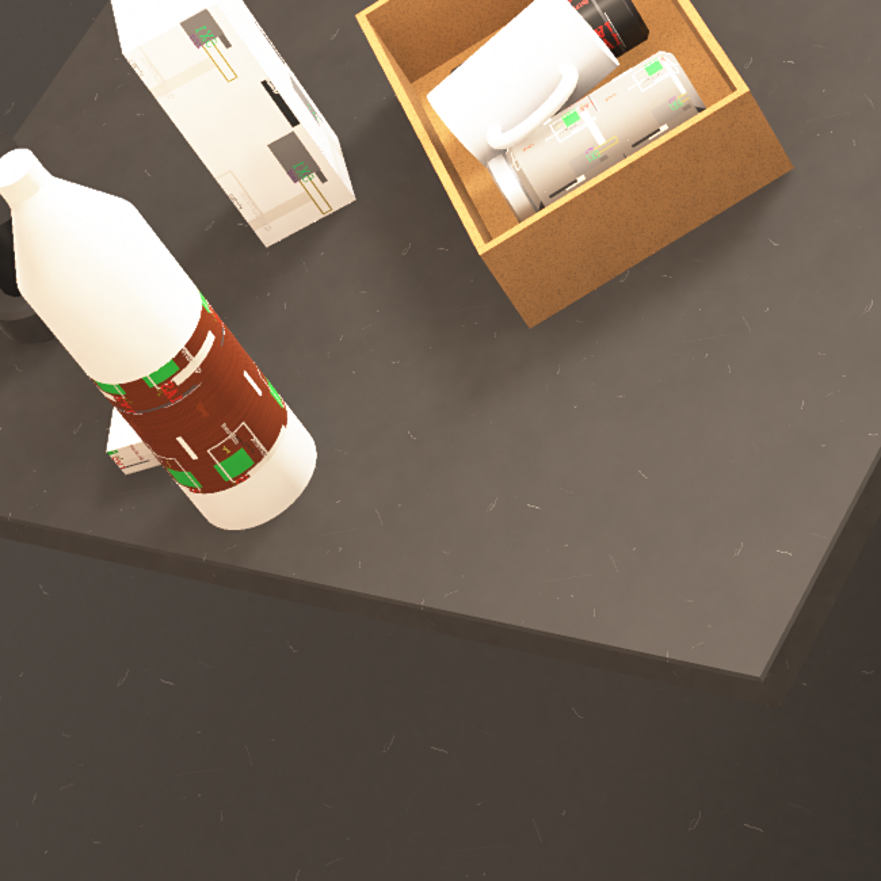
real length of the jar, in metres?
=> 0.14 m
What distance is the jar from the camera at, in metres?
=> 2.18 m
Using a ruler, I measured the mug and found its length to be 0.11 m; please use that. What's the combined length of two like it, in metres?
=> 0.22 m
